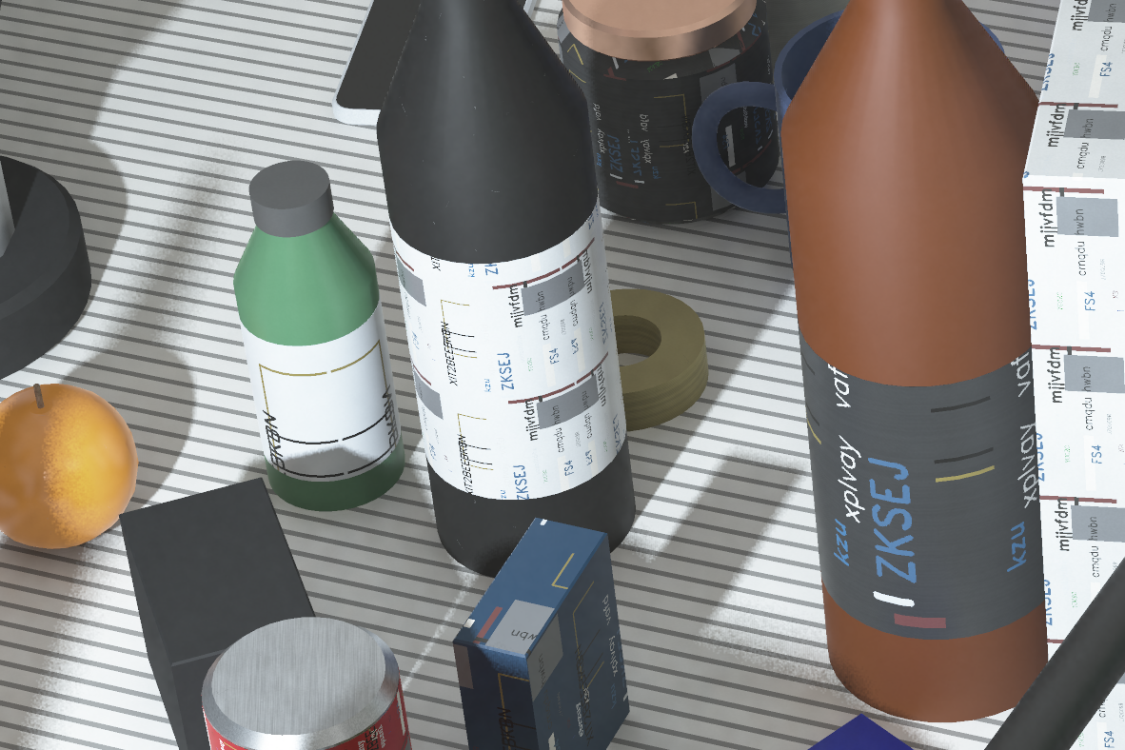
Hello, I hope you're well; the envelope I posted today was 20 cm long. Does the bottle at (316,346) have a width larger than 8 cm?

No

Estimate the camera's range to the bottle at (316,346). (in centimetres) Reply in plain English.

Somewhere near 185 cm.

